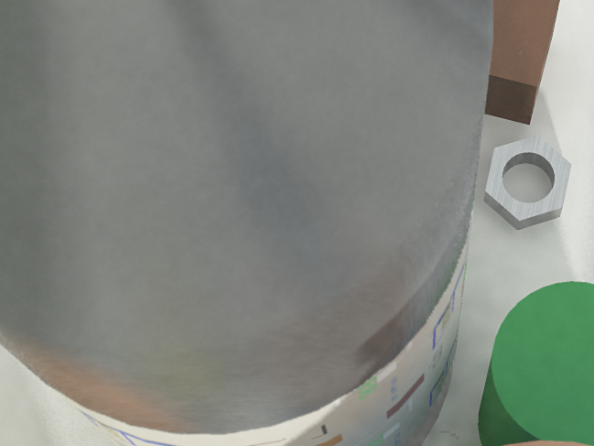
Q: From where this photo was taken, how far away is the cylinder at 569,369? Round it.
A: ~38 centimetres.
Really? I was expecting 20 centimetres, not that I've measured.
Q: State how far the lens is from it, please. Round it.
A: ~38 centimetres.
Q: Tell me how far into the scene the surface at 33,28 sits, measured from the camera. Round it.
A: ~20 centimetres.
